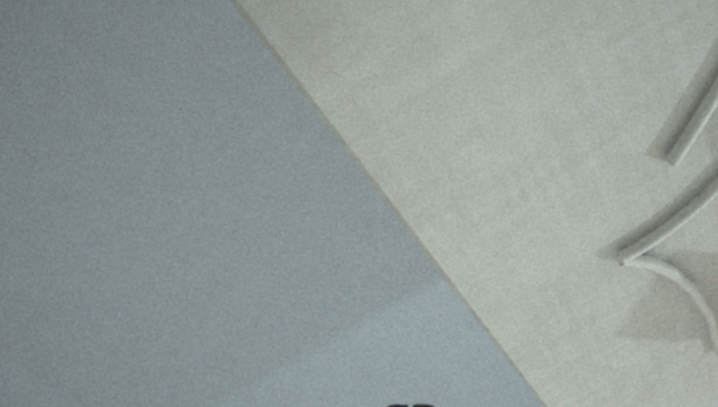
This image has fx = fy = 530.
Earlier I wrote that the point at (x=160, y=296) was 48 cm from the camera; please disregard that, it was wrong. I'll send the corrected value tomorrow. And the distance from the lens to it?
I'd estimate 101.3 cm.
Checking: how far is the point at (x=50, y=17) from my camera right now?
The point at (x=50, y=17) sits about 70.3 cm away.
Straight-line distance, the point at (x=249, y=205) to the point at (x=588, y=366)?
Looks like 77.2 cm.
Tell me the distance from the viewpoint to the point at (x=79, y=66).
It's about 75.3 cm away.
